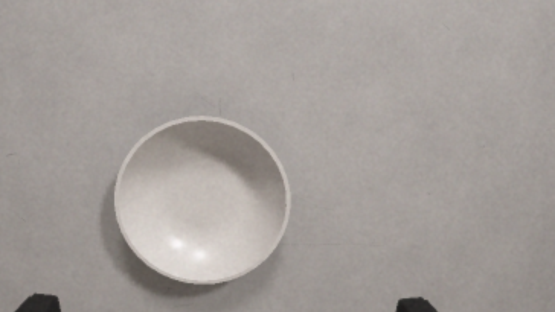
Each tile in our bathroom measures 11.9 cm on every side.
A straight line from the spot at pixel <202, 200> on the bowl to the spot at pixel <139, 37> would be 13.3 cm long.
